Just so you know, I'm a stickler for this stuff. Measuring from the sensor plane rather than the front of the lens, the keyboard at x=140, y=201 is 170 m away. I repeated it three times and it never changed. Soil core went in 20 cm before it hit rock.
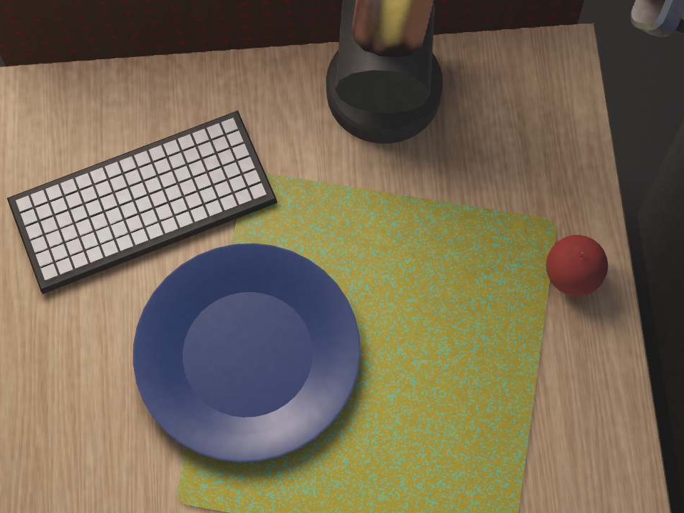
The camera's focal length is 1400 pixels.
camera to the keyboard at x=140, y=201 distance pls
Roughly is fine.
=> I think there's been a mix-up: it looks like 170 cm, not 170 m.
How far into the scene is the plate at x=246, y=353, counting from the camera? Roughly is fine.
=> 164 cm
